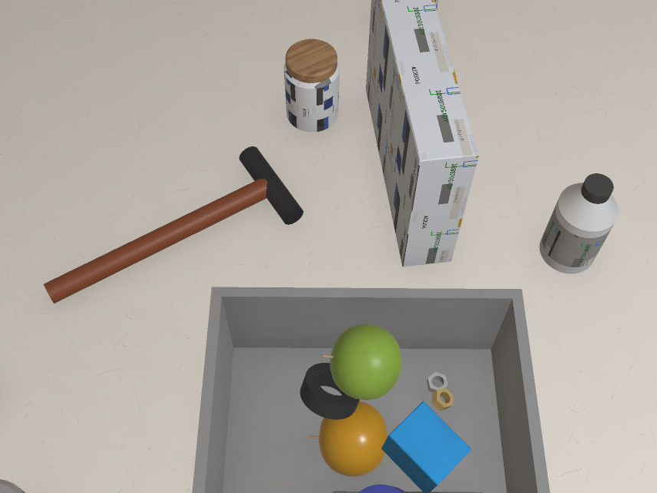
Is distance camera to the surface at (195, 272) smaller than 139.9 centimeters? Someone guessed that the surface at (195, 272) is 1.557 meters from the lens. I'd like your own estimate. Yes.
